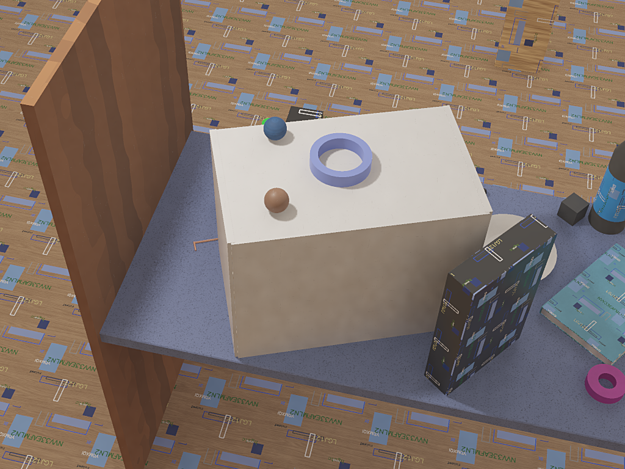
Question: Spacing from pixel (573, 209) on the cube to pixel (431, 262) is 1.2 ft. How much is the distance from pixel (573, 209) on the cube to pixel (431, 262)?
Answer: 1.2 ft.

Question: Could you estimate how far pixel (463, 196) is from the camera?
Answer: 3.8 ft.

